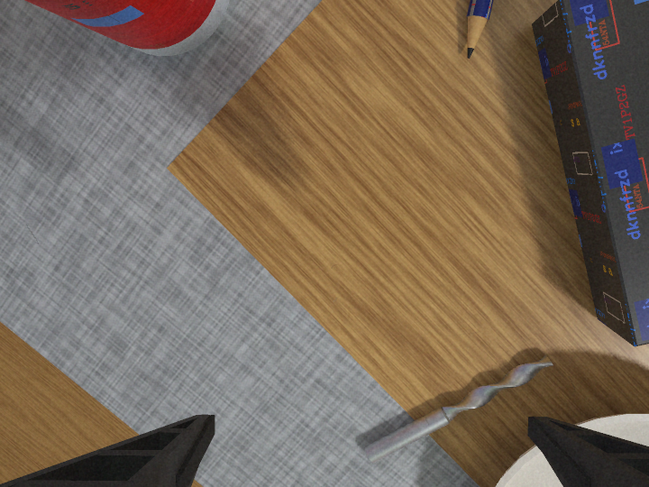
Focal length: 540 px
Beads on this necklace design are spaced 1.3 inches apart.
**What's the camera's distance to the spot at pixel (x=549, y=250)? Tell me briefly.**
Its depth is about 8.9 inches.

